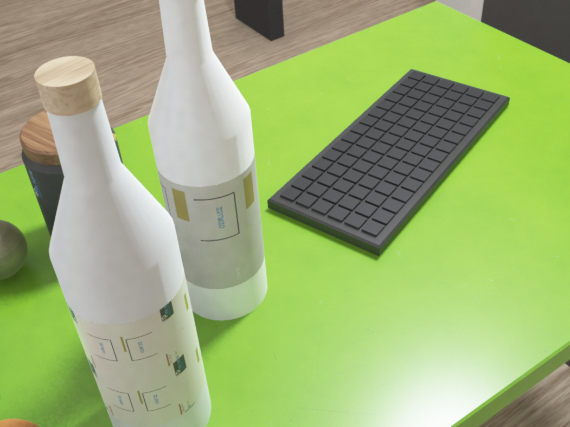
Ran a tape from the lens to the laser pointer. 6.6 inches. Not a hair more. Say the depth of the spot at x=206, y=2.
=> around 102.9 inches
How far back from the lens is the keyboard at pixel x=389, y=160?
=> around 29.8 inches
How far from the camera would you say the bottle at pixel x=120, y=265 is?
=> around 16 inches
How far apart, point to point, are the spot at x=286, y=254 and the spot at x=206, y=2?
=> around 83.2 inches
